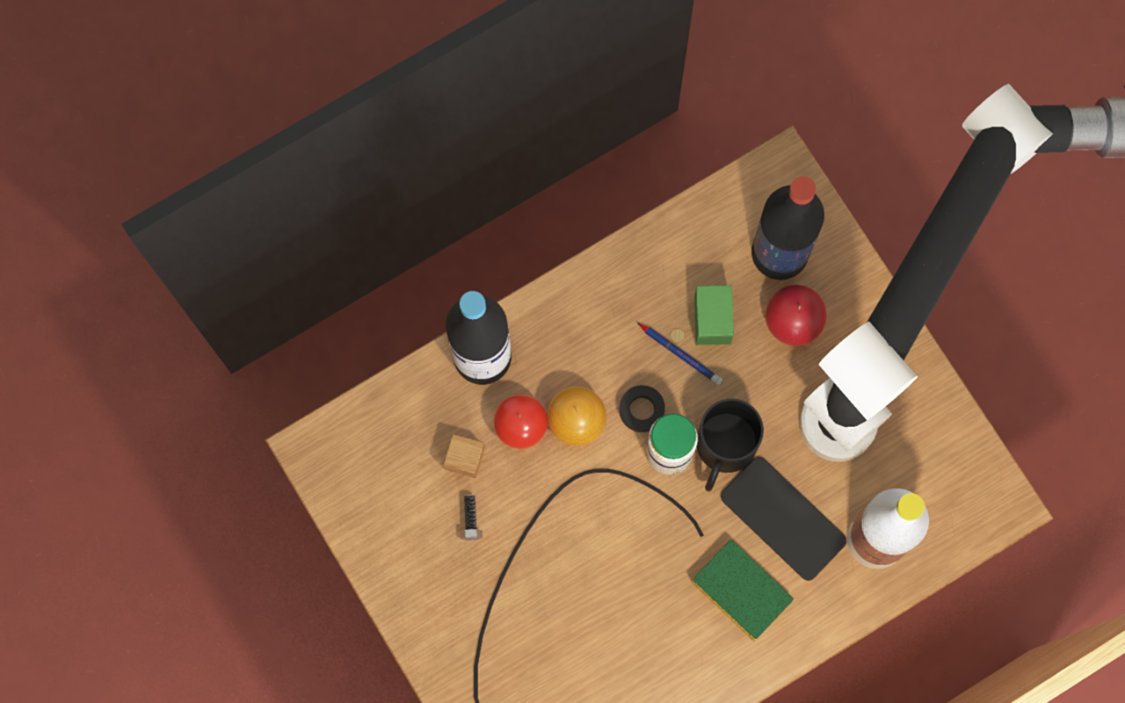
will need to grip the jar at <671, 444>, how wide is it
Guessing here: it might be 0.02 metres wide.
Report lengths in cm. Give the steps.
Distance from the camera ≈ 277.5 cm
Edges: (649, 436), (694, 451)
Span in pixels = √((694 - 649)² + (451 - 436)²) = 47 px
Focal length ≈ 2240 px
Actual span = distance from the camera · span in pixels / focal length = 277.5 · 47 / 2240 = 5.8 cm
